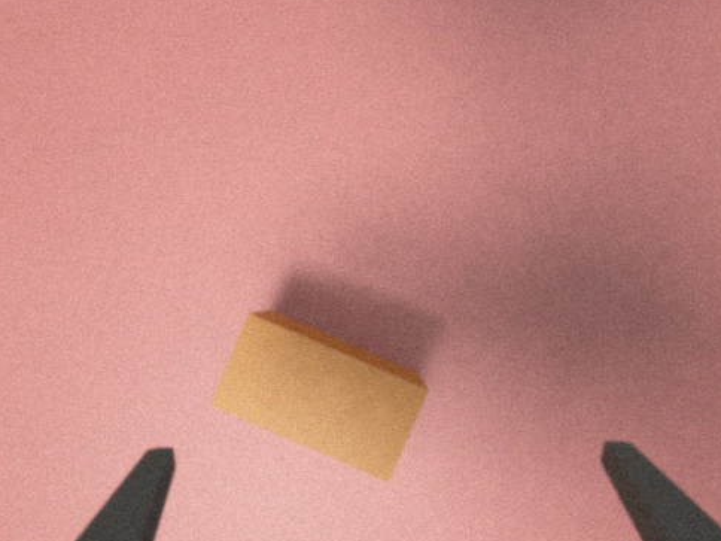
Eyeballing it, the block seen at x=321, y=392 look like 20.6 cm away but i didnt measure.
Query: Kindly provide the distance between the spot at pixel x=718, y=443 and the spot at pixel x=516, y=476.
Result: A string stretched from the spot at pixel x=718, y=443 to the spot at pixel x=516, y=476 would measure 7 cm.
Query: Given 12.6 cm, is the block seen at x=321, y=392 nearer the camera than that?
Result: no
